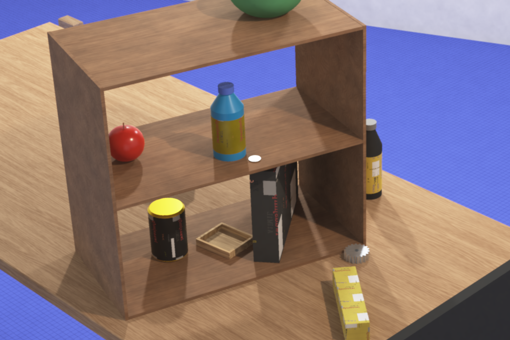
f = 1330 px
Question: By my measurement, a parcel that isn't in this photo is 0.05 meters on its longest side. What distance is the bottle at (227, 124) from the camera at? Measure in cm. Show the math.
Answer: Real size ≈ 15.3 cm
Edges: (225, 81), (230, 161)
Size in the image = √((230 - 225)² + (161 - 81)²) = 80 px
Distance = focal length · real size / size in the image = 1330 · 15.3 / 80 = 254.4 cm
